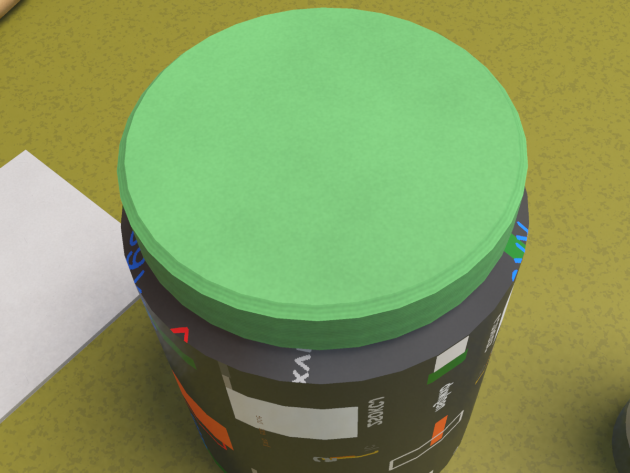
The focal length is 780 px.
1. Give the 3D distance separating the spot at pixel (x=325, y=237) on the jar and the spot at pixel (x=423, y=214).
19 mm.
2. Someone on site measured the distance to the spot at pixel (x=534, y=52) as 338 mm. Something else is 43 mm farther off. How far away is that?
381 mm.
